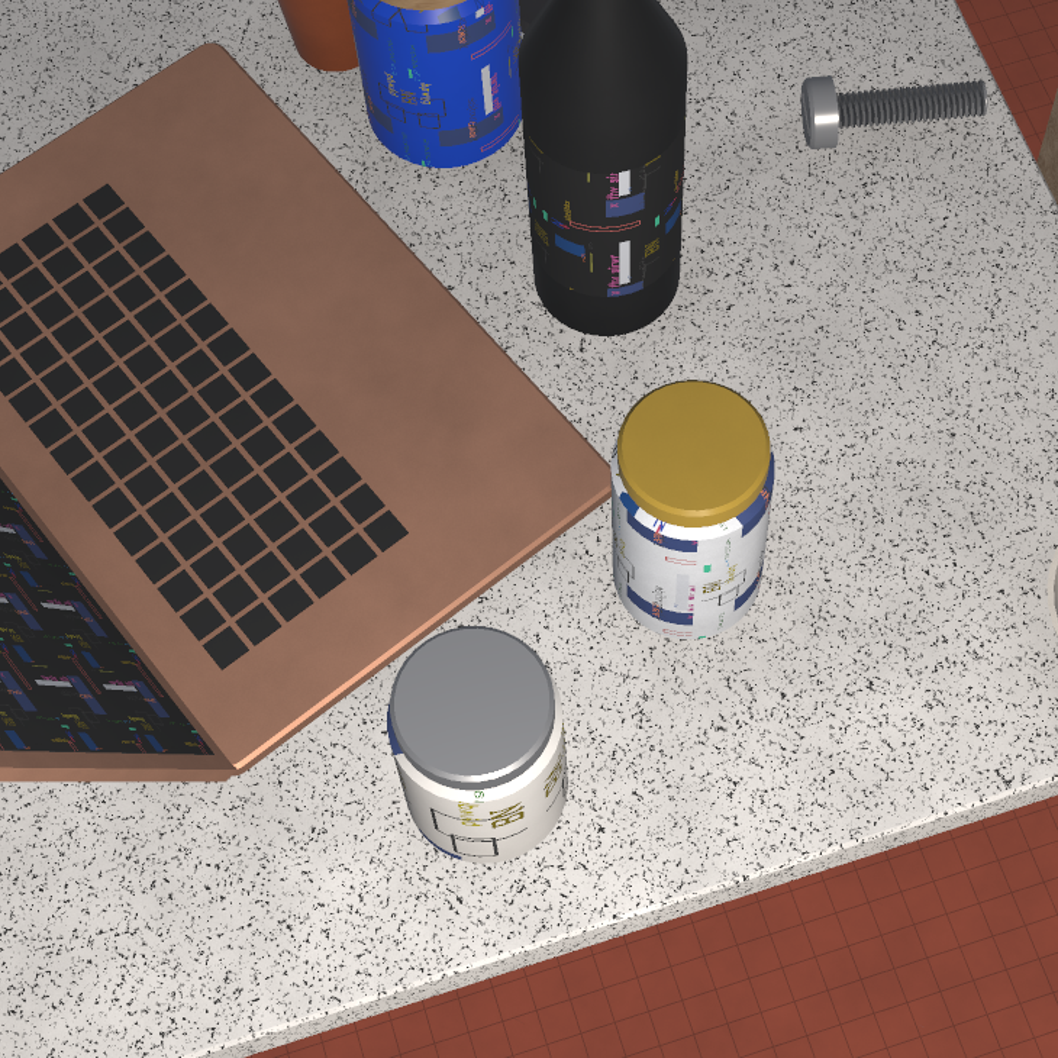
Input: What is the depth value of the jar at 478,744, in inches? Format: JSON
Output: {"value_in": 37.2}
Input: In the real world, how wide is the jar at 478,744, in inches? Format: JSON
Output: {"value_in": 2.9}
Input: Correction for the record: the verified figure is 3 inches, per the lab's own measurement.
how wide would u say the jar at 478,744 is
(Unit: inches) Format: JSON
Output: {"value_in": 3}
